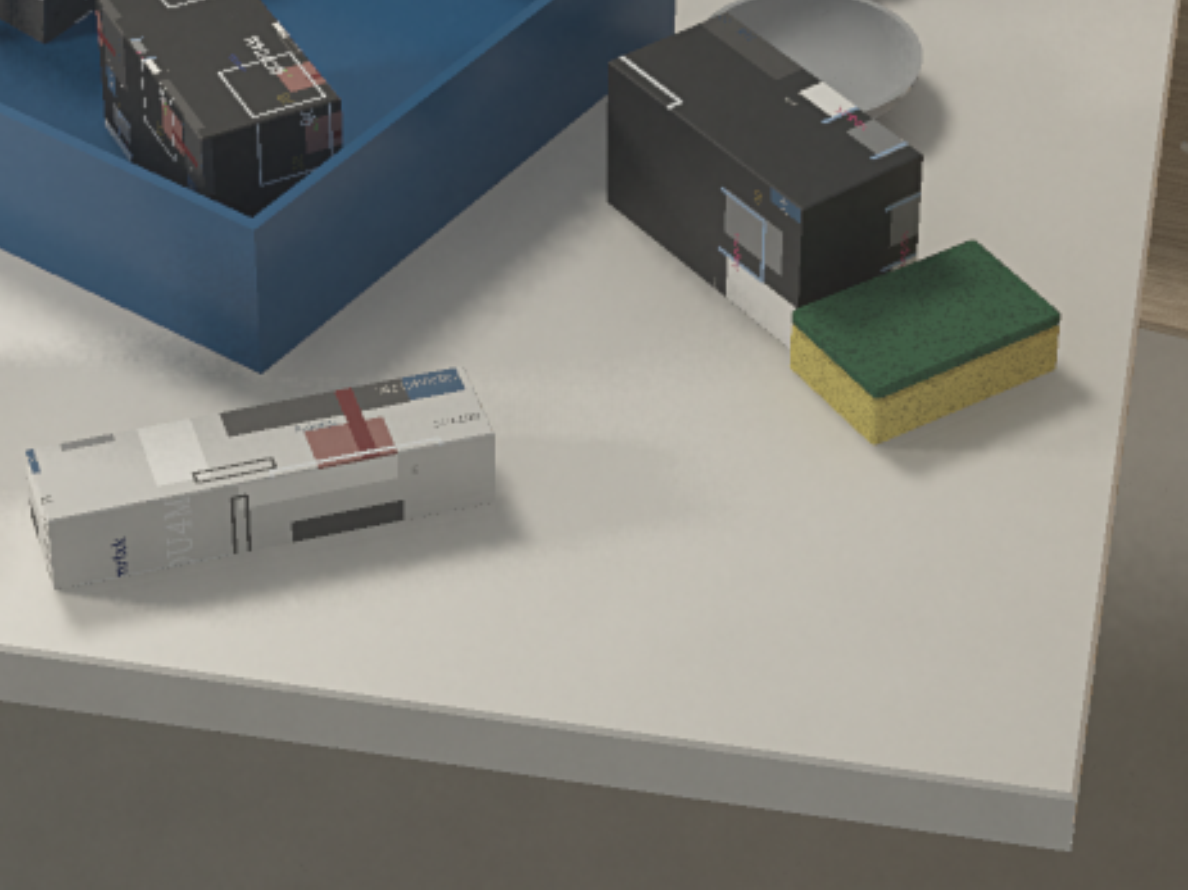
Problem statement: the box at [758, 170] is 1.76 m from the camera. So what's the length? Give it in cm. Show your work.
Depth ≈ 176.0 cm (from the question)
Opposite edges: (615, 59), (884, 273)
Span in the image = √((884 - 615)² + (273 - 59)²) = 344 px
Focal length ≈ 4210 px
Physical span = depth × span in the image / focal length = 176.0 × 344 / 4210 = 14.4 cm
